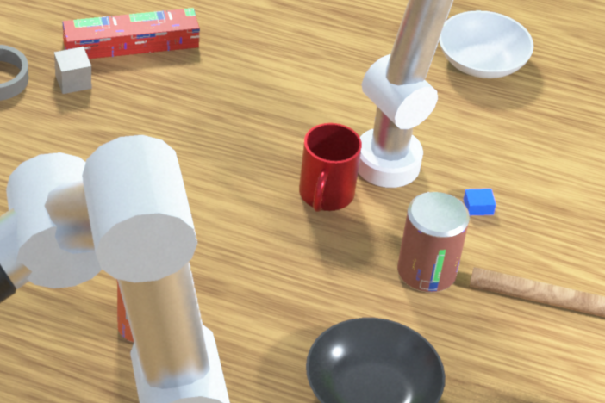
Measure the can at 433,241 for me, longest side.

Around 13 centimeters, longest side.

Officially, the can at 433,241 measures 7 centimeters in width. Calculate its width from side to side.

7 centimeters wide.

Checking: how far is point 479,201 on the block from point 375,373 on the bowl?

I get 30 centimeters.

